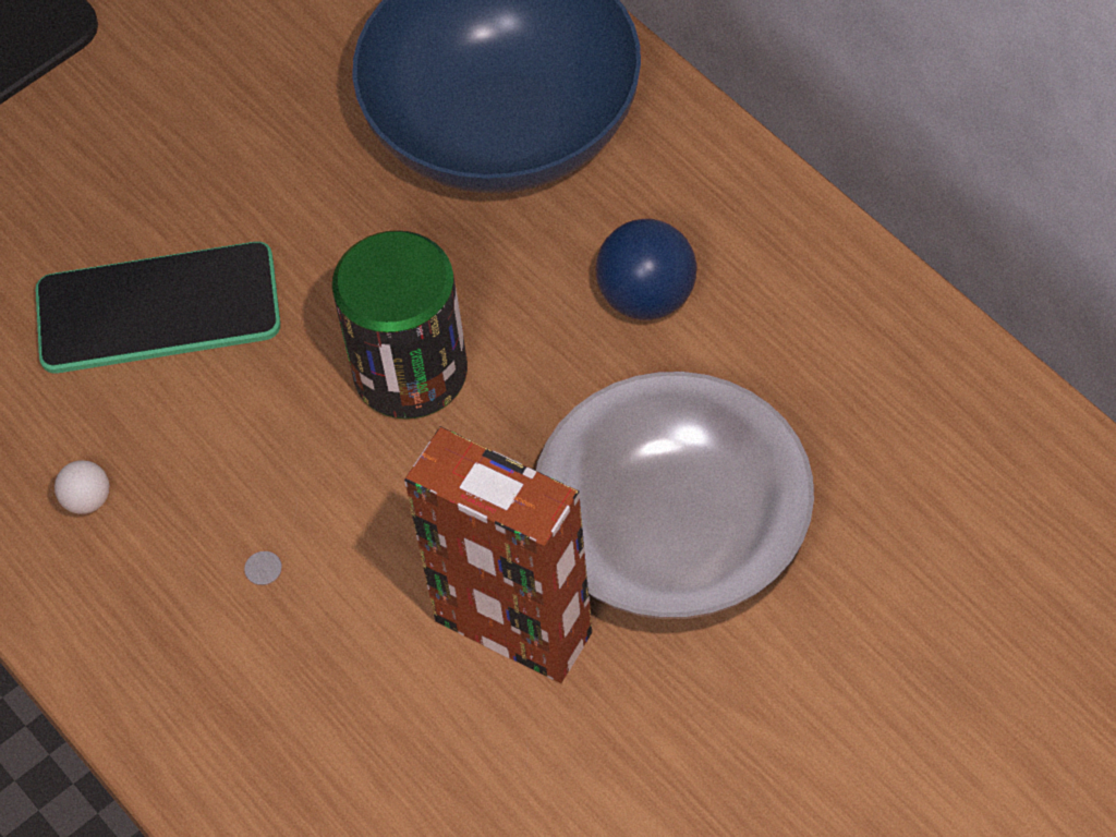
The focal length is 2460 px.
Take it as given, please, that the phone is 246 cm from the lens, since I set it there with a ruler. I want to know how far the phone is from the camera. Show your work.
Distance = 246.0 cm (your figure)
No estimate is needed, so the answer is 246.0 cm.
